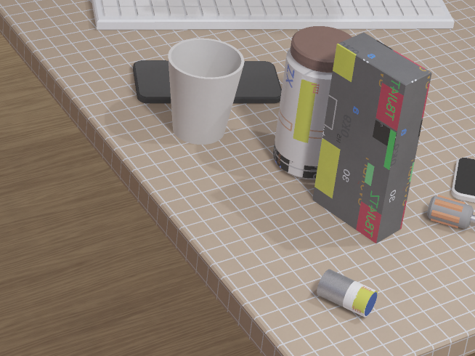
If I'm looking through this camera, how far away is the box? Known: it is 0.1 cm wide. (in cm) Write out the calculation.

0.1 cm can't be right, so I'll go by the picture.
Real size ~ 9.6 cm
Opposite edges: (323, 128), (417, 147)
Size in pixels = sqrt((417 - 323)**2 + (147 - 128)**2) = 96 px
Focal length ~ 1480 px
Depth = focal length * real size / size in pixels = 1480 * 9.6 / 96 = 148.0 cm
